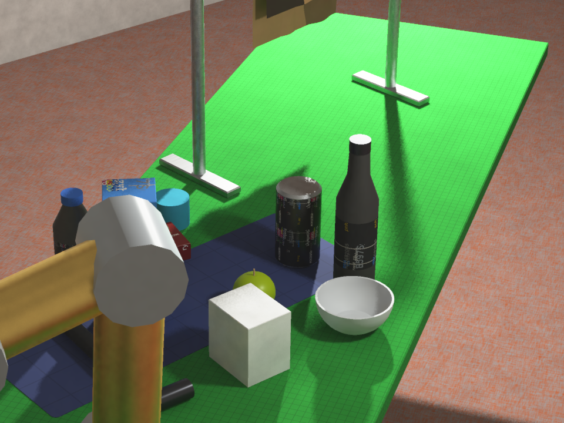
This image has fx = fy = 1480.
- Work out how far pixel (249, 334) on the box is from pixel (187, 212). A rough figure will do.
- 42 cm
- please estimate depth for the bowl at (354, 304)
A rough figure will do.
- 206 cm
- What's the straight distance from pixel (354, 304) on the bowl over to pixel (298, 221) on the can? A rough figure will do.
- 15 cm
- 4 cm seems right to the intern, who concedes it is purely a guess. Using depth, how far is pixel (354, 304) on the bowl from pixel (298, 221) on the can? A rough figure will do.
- 15 cm
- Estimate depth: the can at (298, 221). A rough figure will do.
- 211 cm
